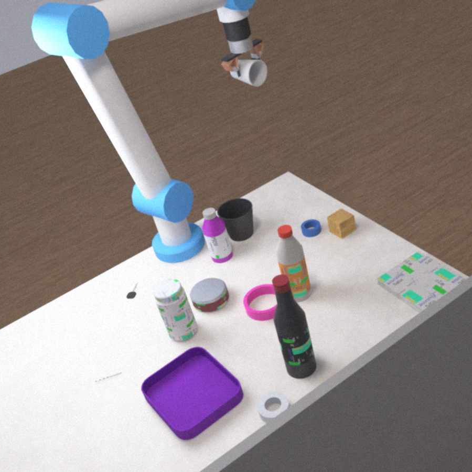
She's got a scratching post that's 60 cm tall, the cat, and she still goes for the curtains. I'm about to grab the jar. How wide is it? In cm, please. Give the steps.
Distance ≈ 134.8 cm
Endpoints: (160, 315), (189, 303)
Span in pixels = √((189 - 160)² + (315 - 303)²) = 31 px
Focal length ≈ 650 px
Actual span = distance × span in pixels / focal length = 134.8 × 31 / 650 = 6.4 cm
